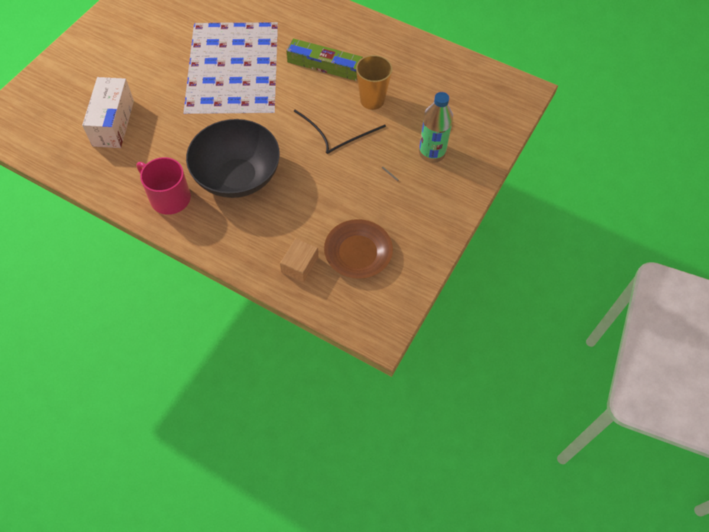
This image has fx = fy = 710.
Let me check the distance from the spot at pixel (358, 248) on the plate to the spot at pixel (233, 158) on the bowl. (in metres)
0.36m
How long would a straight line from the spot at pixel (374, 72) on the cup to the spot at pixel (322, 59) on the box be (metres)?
0.13m
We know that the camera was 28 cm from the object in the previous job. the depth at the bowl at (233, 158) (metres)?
1.57m
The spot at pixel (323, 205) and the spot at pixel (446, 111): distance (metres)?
0.32m
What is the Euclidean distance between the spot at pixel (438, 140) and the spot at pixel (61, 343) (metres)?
1.32m
